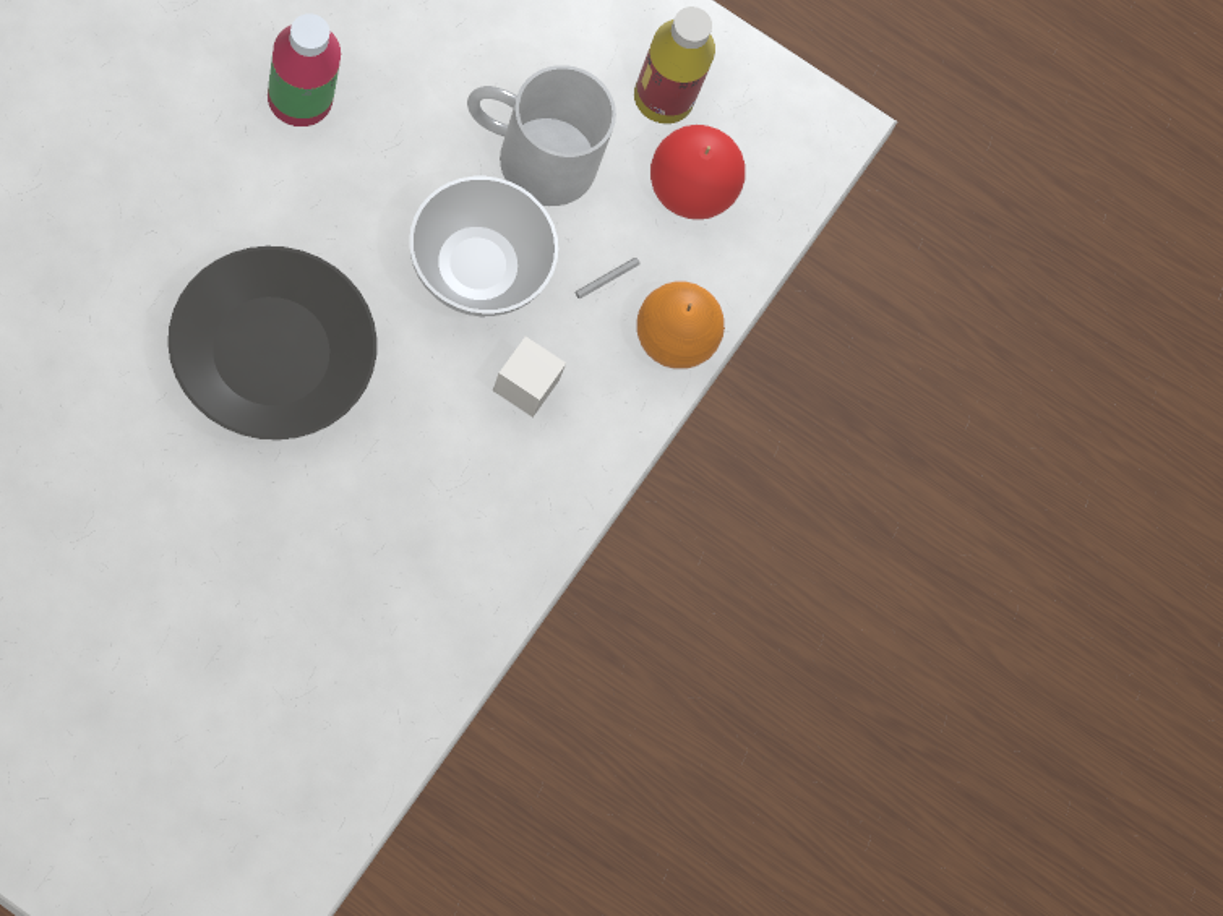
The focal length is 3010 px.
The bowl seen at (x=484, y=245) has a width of 0.11 m.
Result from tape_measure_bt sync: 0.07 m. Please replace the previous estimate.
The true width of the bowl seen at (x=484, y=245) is 0.07 m.
